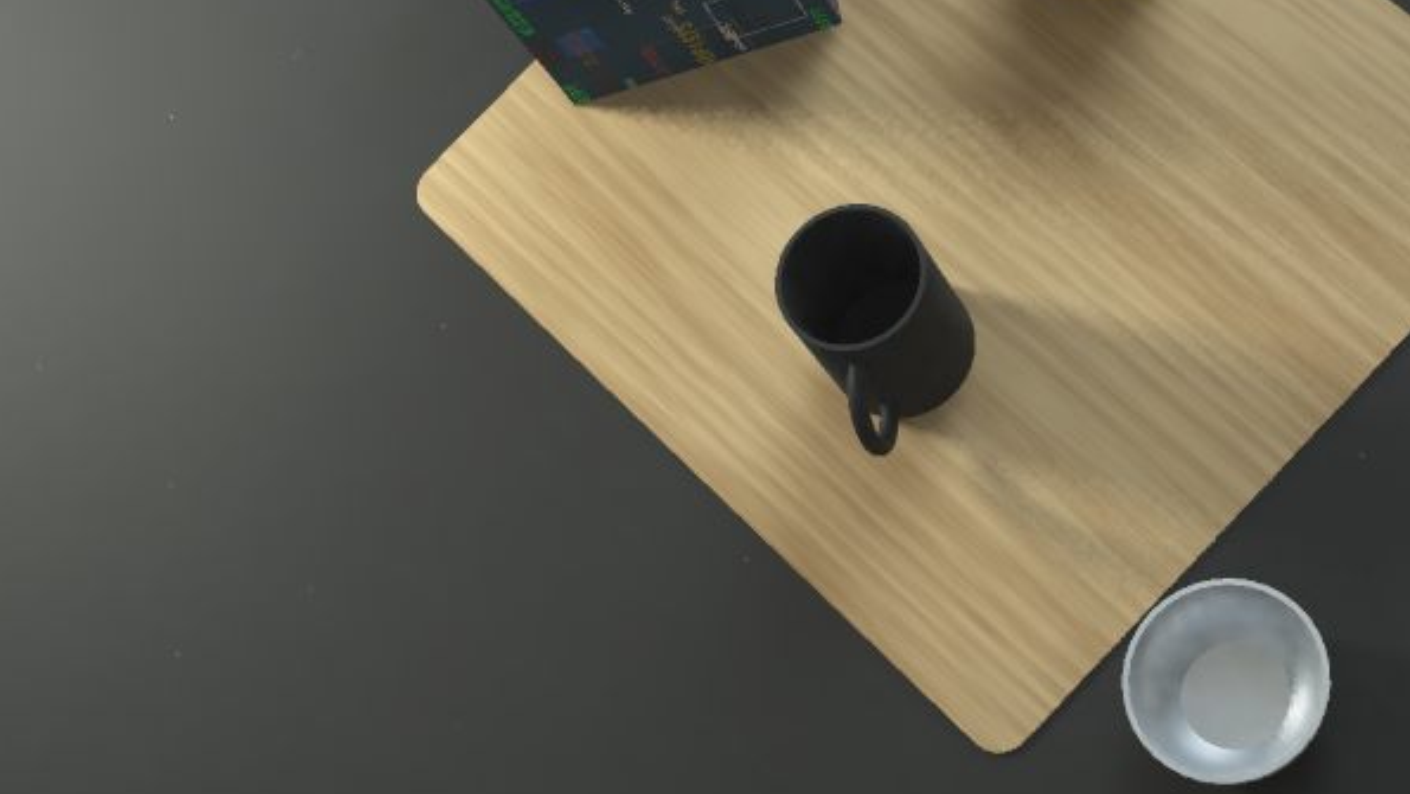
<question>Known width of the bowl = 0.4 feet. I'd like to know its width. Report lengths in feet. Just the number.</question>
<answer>0.4</answer>
